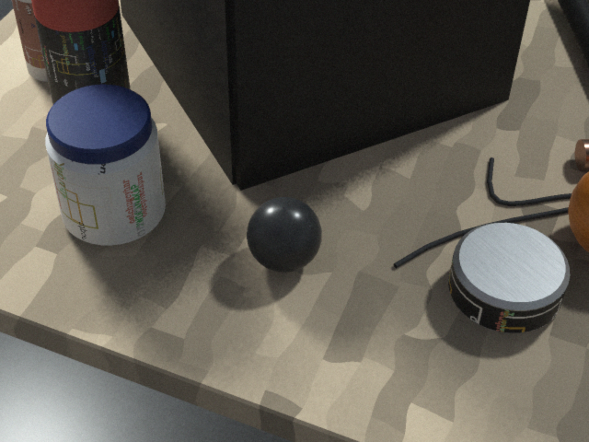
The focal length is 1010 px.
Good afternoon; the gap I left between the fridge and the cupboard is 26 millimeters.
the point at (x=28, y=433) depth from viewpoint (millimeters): 1380
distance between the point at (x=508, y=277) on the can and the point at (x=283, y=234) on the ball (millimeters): 164
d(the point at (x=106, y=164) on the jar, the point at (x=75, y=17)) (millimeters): 128
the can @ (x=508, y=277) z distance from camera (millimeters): 723
